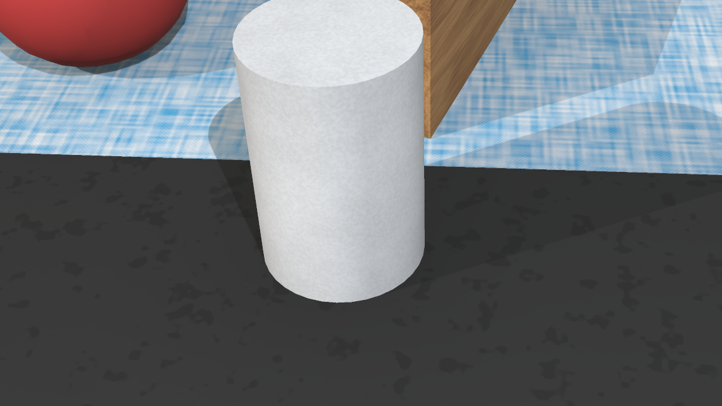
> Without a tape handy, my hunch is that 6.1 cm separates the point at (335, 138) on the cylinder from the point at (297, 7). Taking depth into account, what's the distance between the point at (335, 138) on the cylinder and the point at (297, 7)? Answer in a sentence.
That's roughly 3.3 cm.
